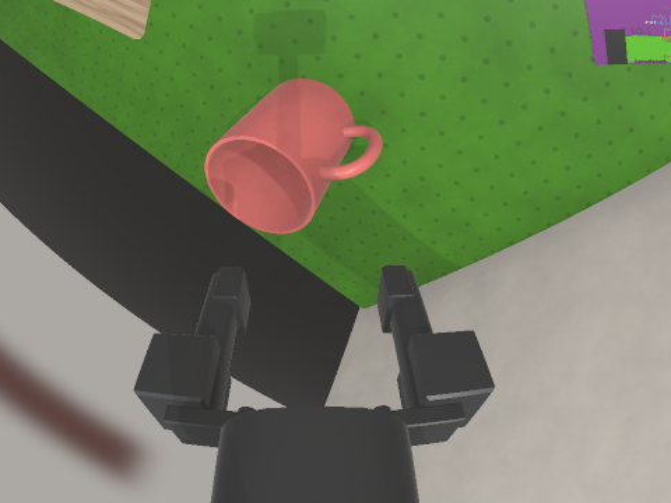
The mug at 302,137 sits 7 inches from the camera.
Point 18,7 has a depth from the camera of 7 inches.
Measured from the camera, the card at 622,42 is 5 inches away.
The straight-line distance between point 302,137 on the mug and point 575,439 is 9 inches.
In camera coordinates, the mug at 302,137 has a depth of 7 inches.
